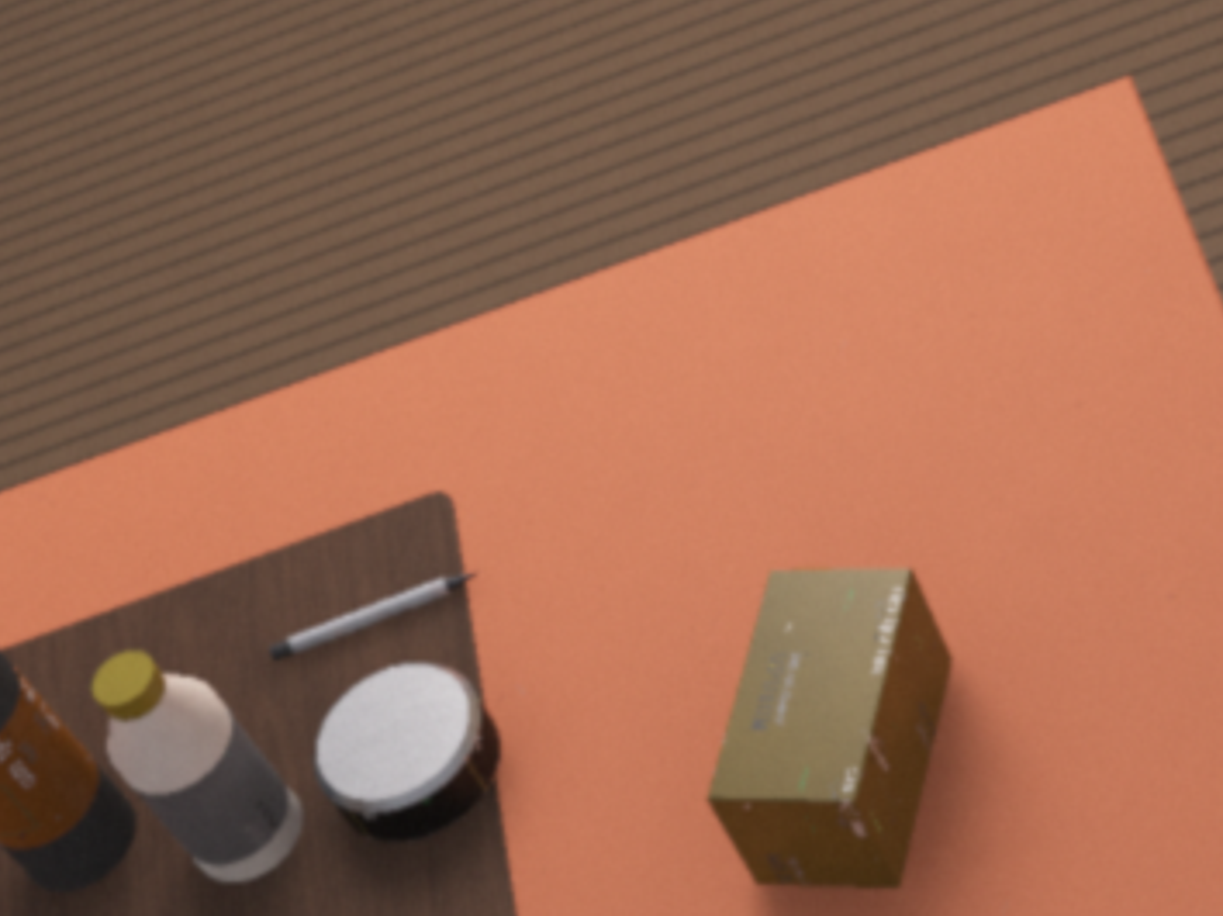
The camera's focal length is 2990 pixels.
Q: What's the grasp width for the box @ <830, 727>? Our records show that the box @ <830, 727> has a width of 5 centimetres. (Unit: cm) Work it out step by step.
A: Actual size ≈ 5.0 cm (given)
So the width is 5.0 cm.
